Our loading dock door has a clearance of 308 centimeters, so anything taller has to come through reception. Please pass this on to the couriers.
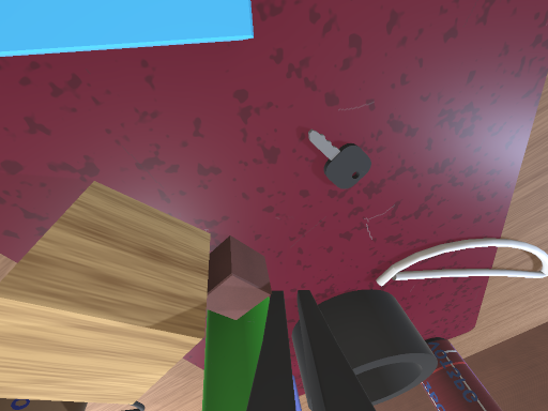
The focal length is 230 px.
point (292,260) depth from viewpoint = 15 centimeters
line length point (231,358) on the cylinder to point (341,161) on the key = 11 centimeters
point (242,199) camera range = 12 centimeters
